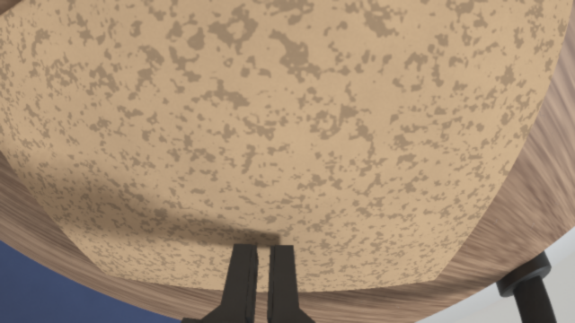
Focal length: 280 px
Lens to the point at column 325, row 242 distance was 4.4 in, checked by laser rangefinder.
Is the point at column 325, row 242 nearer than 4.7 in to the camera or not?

yes

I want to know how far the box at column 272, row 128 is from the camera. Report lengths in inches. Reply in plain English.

The box at column 272, row 128 sits 2.9 in from the camera.

